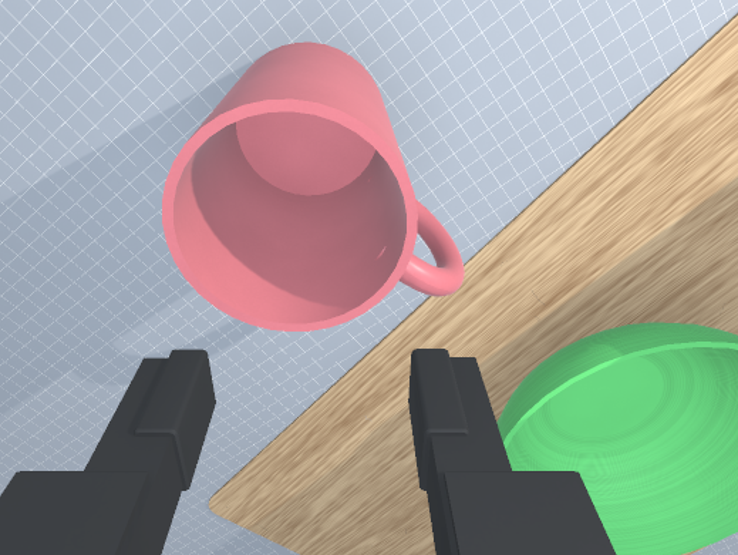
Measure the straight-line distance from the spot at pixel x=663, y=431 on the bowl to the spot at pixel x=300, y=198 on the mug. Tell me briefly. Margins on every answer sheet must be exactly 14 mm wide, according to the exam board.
roughly 264 mm

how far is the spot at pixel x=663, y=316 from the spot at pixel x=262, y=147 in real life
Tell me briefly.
Around 232 mm, point to point.

